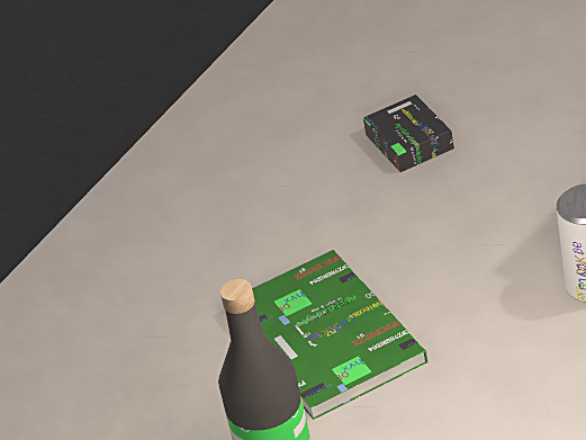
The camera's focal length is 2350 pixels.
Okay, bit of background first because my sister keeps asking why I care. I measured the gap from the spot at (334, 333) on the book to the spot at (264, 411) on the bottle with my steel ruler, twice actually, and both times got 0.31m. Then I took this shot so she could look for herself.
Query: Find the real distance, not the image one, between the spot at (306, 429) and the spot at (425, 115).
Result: 0.6m.
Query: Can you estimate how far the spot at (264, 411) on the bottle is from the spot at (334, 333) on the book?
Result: 0.31m.
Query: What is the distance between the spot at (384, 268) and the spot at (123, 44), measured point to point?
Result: 1.94m.
